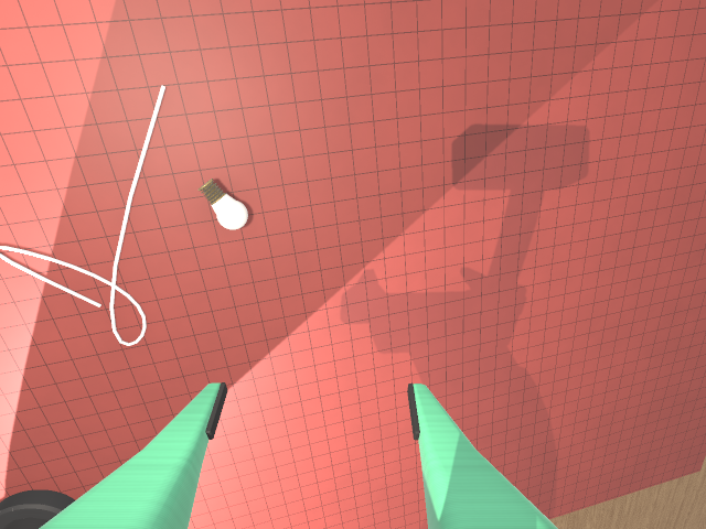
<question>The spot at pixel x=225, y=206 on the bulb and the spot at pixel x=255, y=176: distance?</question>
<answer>4.2 centimeters</answer>
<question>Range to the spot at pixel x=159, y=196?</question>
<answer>33.9 centimeters</answer>
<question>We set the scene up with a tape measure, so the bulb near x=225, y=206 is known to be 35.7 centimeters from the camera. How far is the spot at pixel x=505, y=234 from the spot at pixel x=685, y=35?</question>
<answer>28.9 centimeters</answer>
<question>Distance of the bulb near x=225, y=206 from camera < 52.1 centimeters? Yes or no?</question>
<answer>yes</answer>
